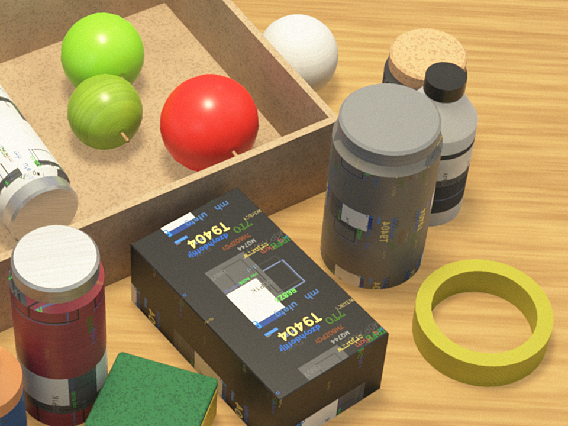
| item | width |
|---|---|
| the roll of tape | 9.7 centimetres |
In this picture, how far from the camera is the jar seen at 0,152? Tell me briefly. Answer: The camera is 124.2 centimetres from the jar seen at 0,152.
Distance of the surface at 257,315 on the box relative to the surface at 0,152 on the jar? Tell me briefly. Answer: It comes to 24.2 centimetres.
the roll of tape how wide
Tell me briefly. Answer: From what you told me, 9.7 centimetres.
